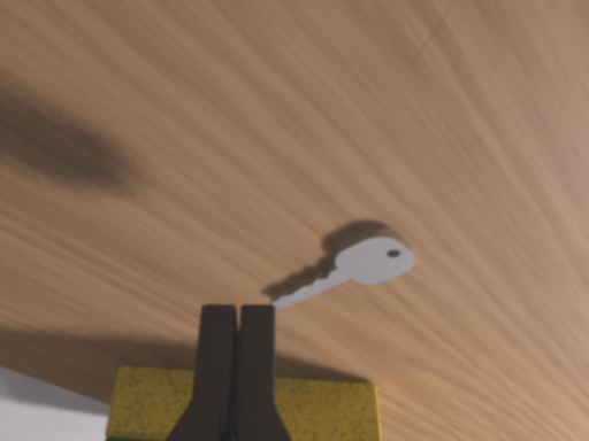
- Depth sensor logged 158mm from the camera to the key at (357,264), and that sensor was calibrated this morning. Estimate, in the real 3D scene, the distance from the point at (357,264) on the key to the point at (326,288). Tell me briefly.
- Straight line: 16mm.
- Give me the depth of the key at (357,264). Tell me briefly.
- Based on your figure, 158mm.
